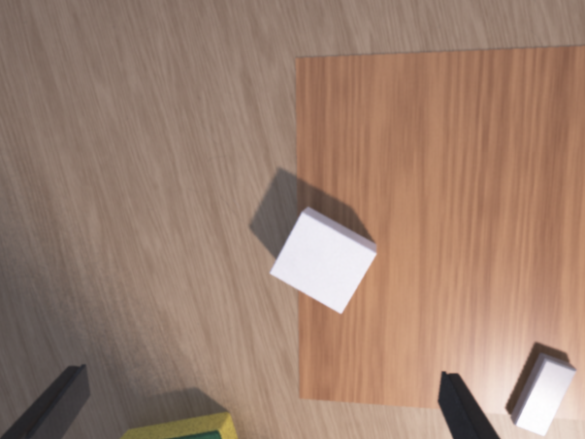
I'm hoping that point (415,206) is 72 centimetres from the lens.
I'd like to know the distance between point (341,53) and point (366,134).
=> ~6 centimetres
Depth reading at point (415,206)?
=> ~35 centimetres
